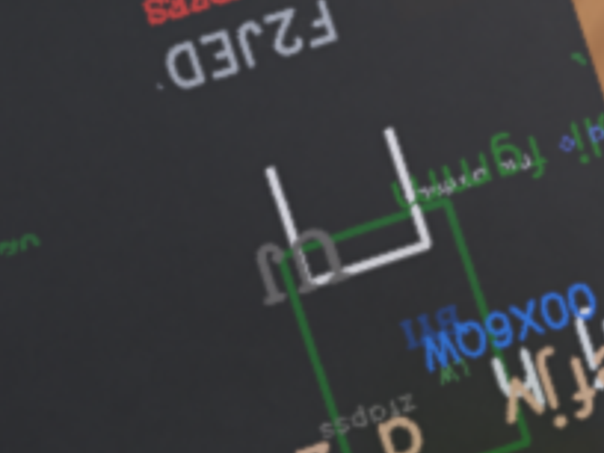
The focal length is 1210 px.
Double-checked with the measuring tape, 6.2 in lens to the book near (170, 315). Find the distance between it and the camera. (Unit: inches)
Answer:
6.2 in
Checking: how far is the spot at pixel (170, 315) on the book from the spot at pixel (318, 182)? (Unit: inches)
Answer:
1 in
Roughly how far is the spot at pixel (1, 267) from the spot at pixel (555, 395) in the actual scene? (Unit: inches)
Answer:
2.8 in
